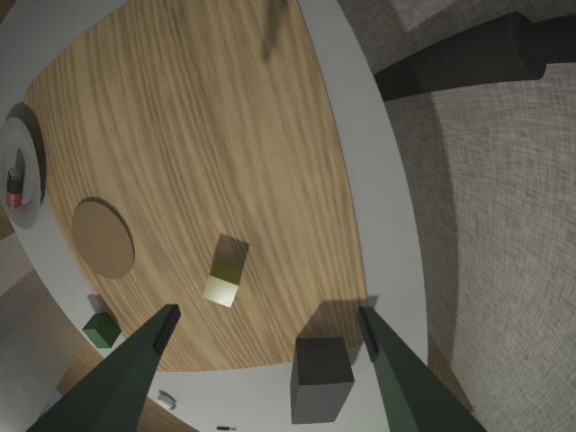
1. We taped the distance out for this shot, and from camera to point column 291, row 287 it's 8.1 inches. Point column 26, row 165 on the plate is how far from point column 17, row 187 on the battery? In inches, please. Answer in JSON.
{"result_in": 1.1}
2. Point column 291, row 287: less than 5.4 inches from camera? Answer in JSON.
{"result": false}
